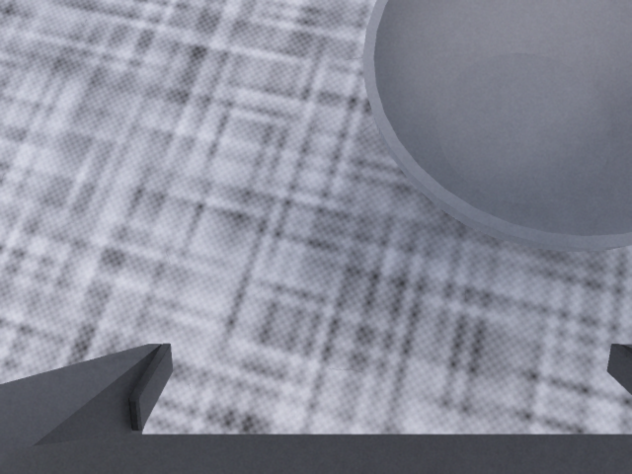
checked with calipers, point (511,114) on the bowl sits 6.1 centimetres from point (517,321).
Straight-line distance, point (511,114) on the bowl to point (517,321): 6.1 centimetres.
